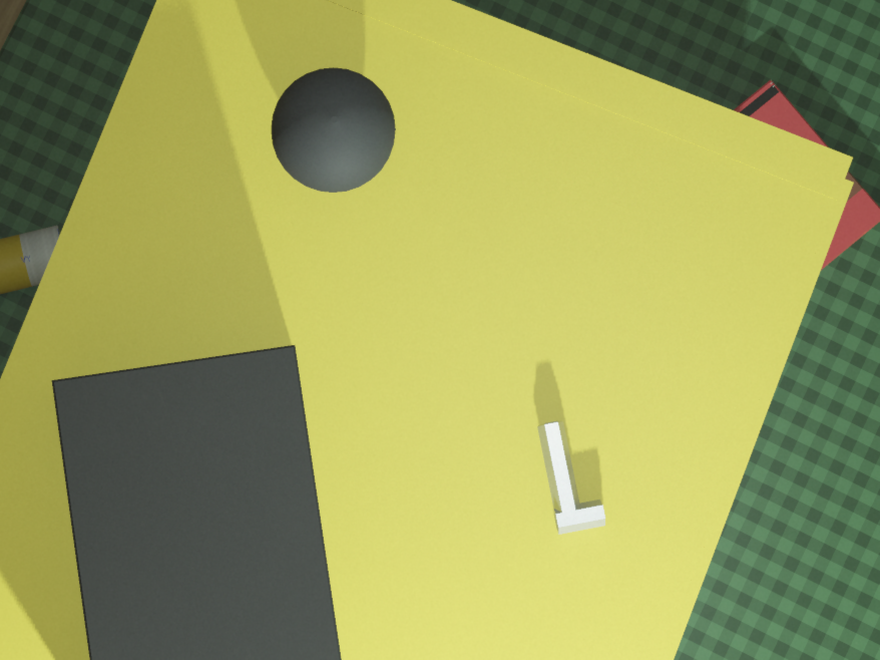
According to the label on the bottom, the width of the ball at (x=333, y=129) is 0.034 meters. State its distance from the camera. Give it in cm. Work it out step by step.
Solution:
Actual size = 3.4 cm (from the question)
Opposite edges: (289, 174), (377, 86)
Size in the image = √((377 − 289)² + (174 − 86)²) = 124 px
Focal length ≈ 3130 px
Depth = focal length × actual size ÷ size in the image = 3130 × 3.4 ÷ 124 = 85.8 cm
